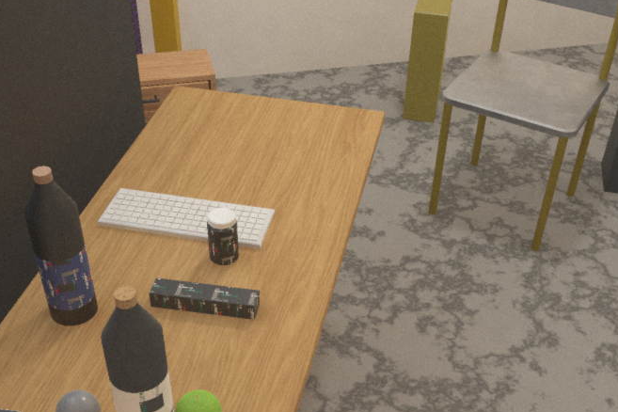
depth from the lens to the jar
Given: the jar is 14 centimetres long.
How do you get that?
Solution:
Real size ≈ 14.0 cm (given)
Edge pixels: (221, 208), (224, 264)
Size in the image = √((224 - 221)² + (264 - 208)²) = 56 px
Focal length ≈ 810 px
Distance = focal length × real size / size in the image = 810 × 14.0 / 56 = 202.5 cm
